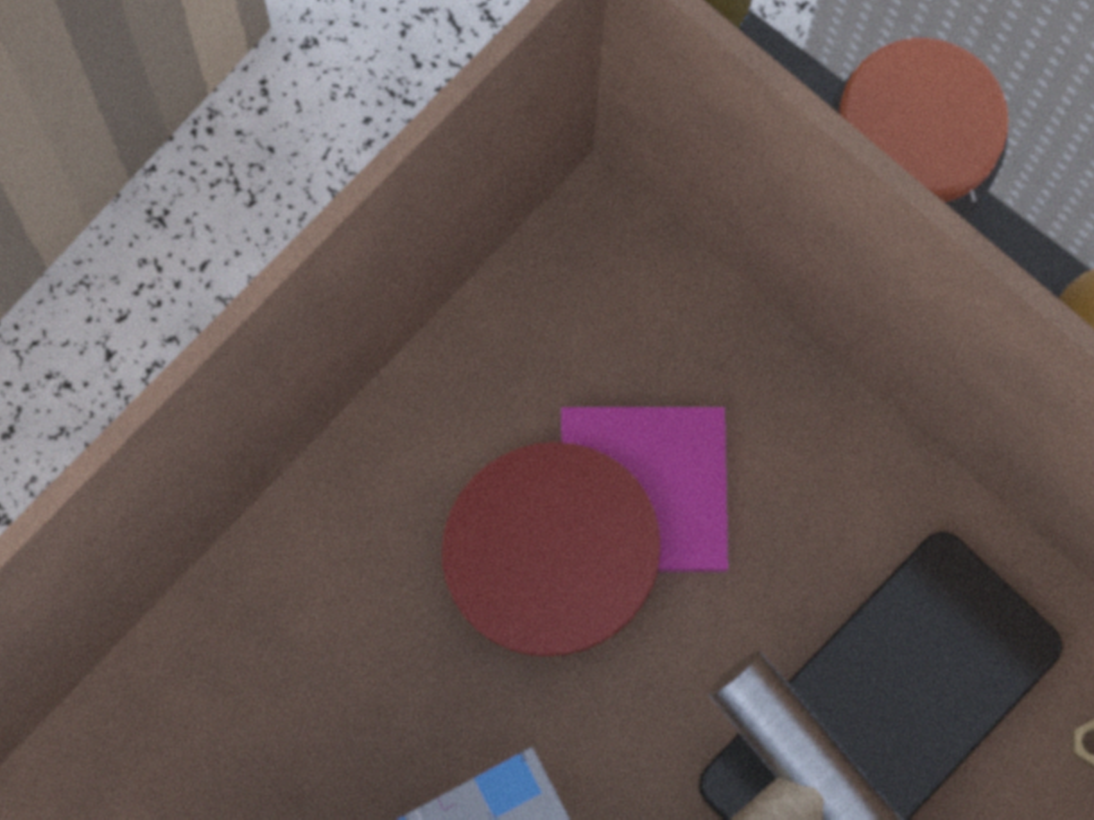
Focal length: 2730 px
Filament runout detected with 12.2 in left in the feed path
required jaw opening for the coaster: 3.5 in
